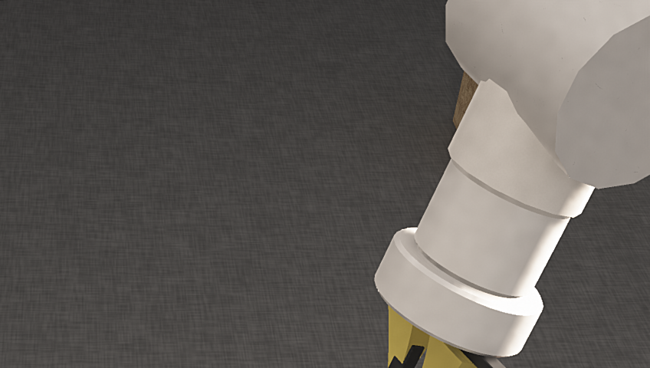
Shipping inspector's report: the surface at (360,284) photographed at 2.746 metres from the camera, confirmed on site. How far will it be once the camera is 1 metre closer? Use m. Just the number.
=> 1.746
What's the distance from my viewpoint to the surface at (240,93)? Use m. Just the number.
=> 3.338
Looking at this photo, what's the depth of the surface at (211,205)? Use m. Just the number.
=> 2.908
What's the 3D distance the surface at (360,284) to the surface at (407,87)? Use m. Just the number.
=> 0.896
